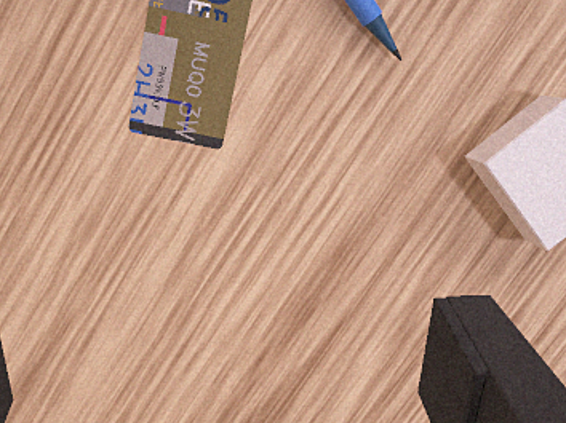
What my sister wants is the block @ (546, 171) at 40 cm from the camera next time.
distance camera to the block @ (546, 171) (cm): 38.3
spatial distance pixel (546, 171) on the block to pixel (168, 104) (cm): 21.1
